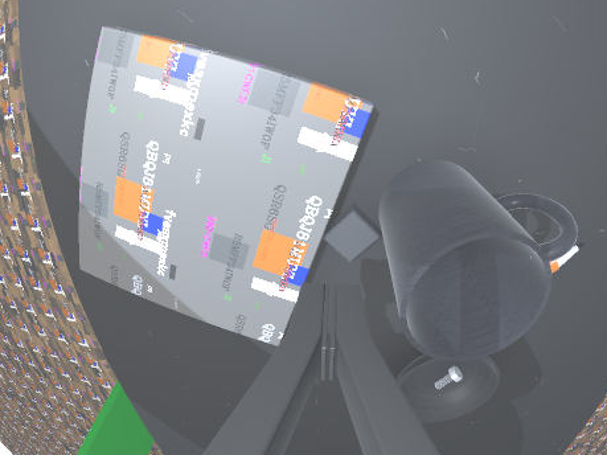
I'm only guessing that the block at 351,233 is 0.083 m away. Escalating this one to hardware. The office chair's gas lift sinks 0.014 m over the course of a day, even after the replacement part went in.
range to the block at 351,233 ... 0.239 m.
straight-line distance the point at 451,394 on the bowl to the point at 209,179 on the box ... 0.299 m.
